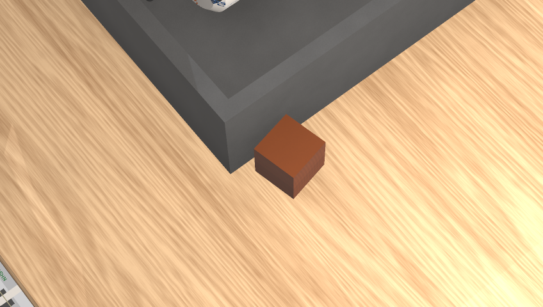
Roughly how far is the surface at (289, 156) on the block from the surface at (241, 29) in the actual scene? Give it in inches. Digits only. 5
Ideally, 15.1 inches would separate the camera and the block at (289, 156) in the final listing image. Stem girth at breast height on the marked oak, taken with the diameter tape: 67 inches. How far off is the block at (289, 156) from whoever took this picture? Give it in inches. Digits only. 28.4
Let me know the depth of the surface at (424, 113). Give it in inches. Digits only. 30.4
